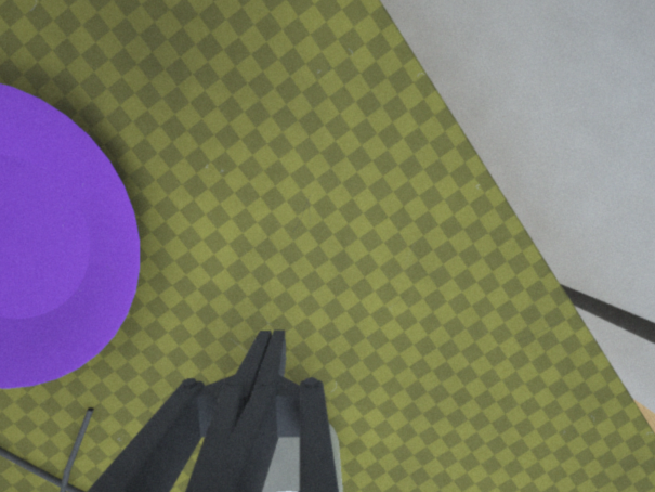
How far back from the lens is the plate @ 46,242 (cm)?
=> 25.2 cm
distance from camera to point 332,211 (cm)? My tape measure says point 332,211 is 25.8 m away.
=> It looks closer to 25.8 cm, so I'd double-check that 25.8 m.
